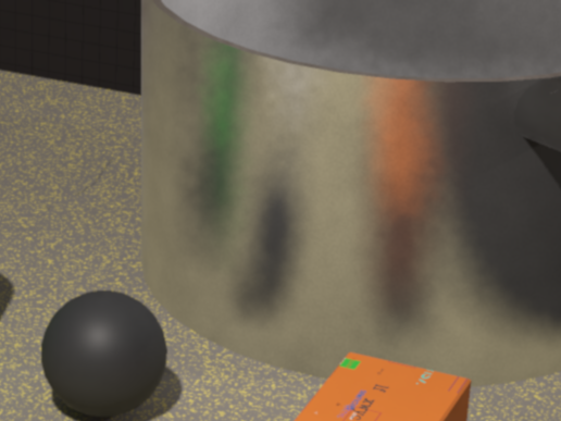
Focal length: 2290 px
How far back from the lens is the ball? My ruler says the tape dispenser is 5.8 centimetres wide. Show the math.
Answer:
Real span ≈ 4.2 cm
Edges: (41, 353), (166, 353)
Span in the image = 166 - 41 = 125 px
Distance from the camera = focal length · real span / span in the image = 2290 · 4.2 / 125 = 76.9 cm
